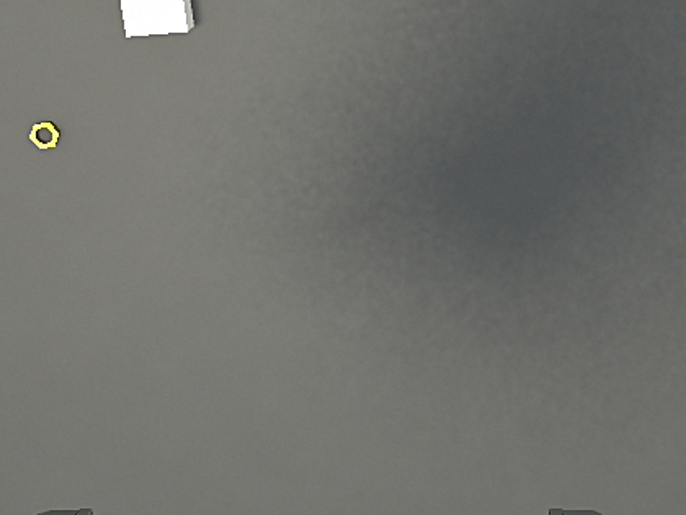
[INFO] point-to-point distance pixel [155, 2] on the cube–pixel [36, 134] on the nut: 3 in
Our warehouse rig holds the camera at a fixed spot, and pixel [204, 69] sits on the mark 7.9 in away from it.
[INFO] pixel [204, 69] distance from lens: 7.9 in
